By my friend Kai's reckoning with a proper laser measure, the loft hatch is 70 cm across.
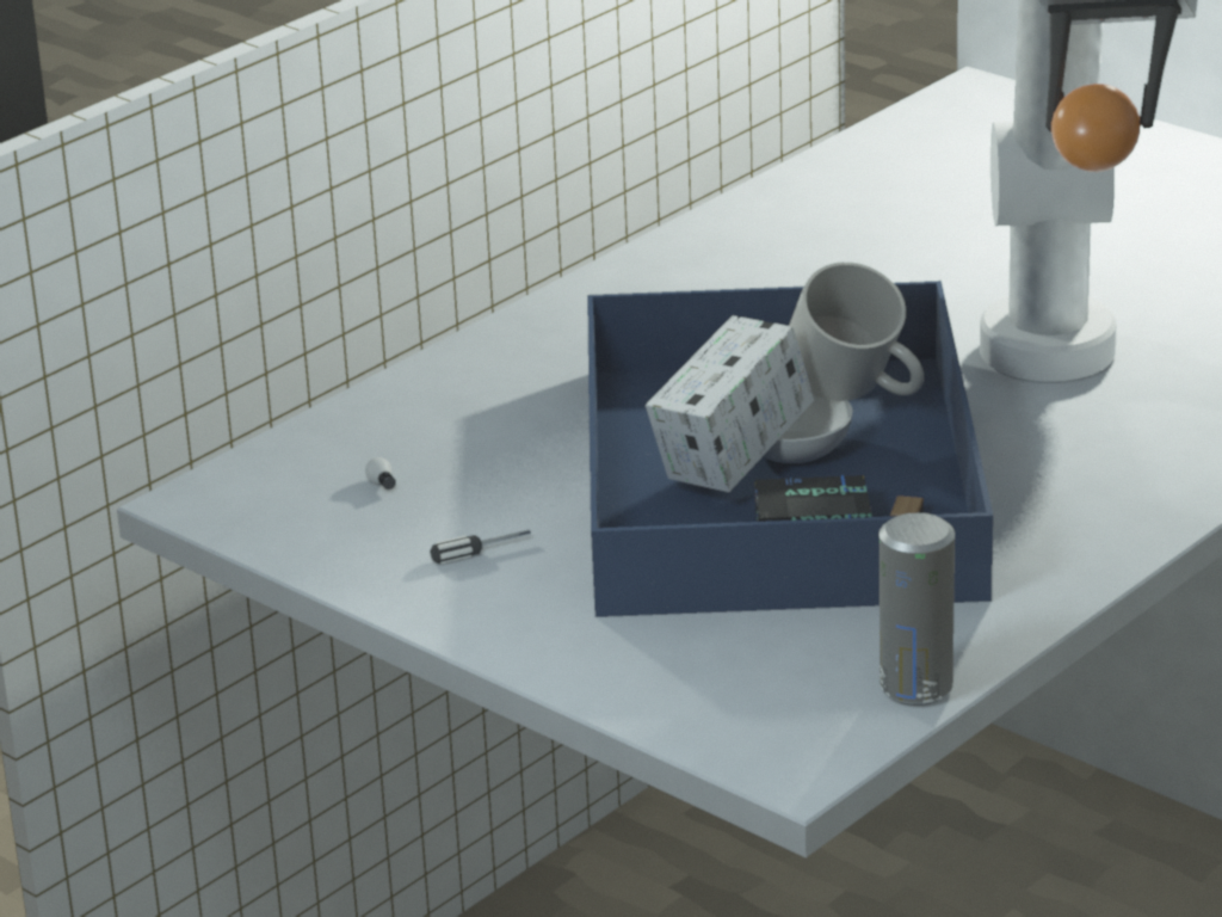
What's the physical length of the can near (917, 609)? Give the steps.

Depth ≈ 247.9 cm
Endpoints: (917, 514), (917, 705)
Span in pixels = 705 - 514 = 191 px
Focal length ≈ 3470 px
Actual span = depth * span in pixels / focal length = 247.9 * 191 / 3470 = 13.6 cm
